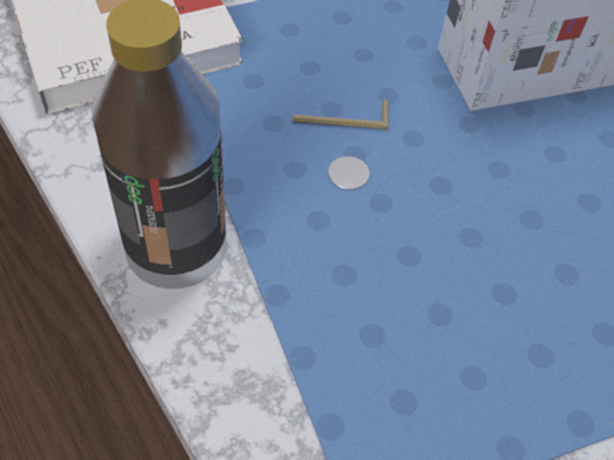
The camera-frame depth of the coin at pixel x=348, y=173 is 49 centimeters.
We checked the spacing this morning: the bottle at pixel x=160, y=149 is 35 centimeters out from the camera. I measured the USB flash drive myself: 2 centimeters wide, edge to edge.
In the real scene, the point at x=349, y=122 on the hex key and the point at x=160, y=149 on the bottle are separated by 19 centimeters, point to point.
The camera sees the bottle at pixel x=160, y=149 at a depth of 35 centimeters.
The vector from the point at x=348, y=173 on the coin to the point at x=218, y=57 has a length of 12 centimeters.
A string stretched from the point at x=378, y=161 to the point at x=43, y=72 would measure 21 centimeters.
